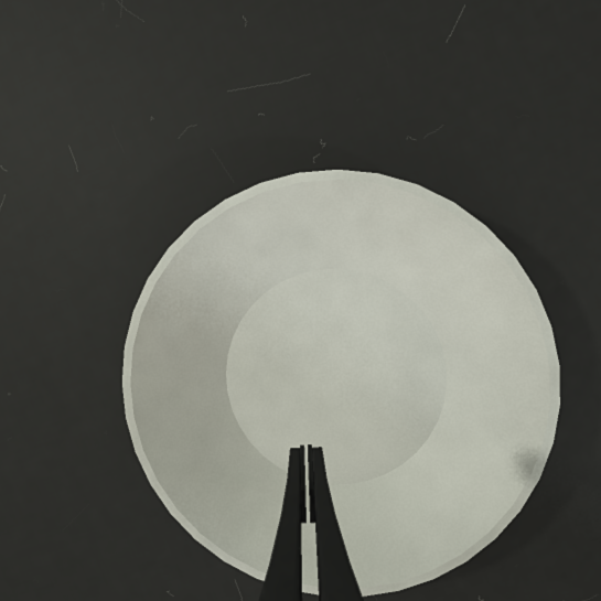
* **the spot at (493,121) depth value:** 0.175m
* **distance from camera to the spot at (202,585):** 0.205m
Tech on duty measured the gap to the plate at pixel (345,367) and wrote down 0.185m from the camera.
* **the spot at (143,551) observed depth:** 0.206m
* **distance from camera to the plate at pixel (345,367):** 0.185m
